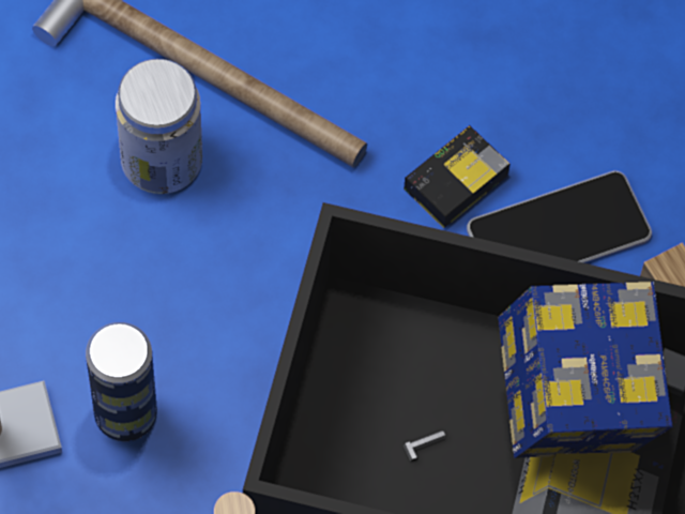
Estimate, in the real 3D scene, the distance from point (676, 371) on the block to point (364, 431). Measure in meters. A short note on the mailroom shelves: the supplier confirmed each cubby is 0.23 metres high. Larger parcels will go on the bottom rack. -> 0.27 meters.
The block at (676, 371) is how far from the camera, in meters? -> 2.22 meters.
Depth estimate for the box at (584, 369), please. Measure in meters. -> 2.13 meters.
